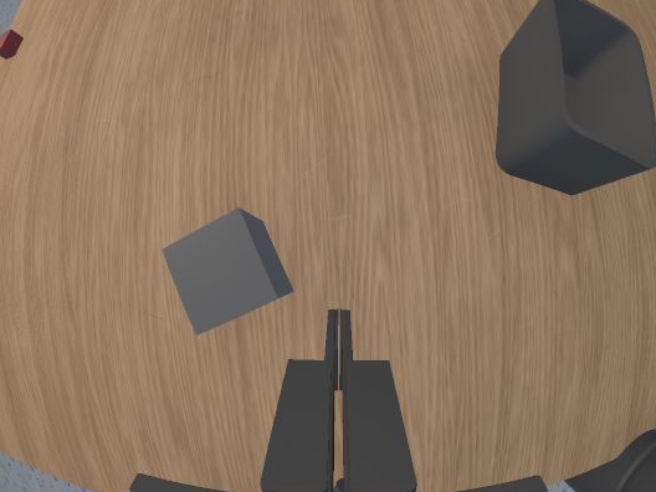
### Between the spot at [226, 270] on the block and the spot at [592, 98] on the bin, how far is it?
236 mm

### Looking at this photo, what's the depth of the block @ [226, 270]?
136 mm

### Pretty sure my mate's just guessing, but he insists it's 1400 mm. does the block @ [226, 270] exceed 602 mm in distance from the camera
No

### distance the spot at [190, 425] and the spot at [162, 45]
255 mm

